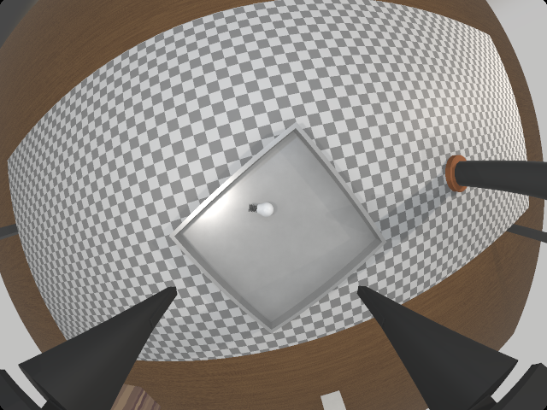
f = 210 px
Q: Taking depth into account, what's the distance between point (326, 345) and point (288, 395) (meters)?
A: 0.77
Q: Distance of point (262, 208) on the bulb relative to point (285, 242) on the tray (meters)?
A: 0.078
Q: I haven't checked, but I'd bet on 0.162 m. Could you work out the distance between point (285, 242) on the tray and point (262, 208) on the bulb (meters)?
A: 0.078
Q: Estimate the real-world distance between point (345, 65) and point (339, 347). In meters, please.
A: 1.743
